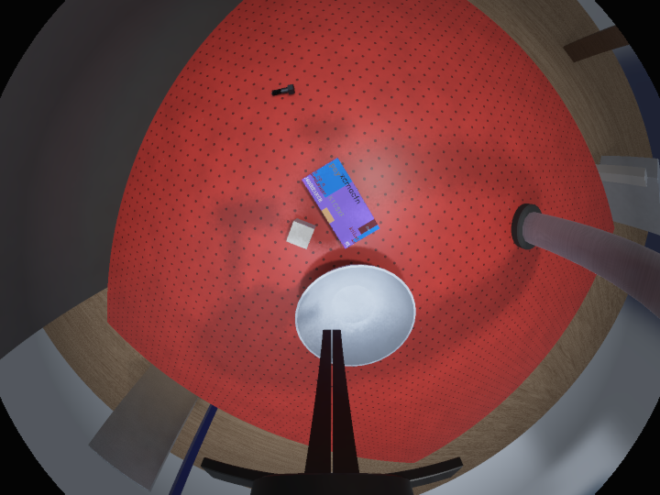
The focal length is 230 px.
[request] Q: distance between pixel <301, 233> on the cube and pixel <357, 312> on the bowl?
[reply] The vector from pixel <301, 233> on the cube to pixel <357, 312> on the bowl has a length of 165 millimetres.
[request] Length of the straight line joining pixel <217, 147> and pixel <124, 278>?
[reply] Going straight from pixel <217, 147> to pixel <124, 278> covers 381 millimetres.
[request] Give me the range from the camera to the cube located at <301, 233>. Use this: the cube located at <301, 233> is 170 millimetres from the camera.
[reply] In camera coordinates, the cube located at <301, 233> has a depth of 170 millimetres.
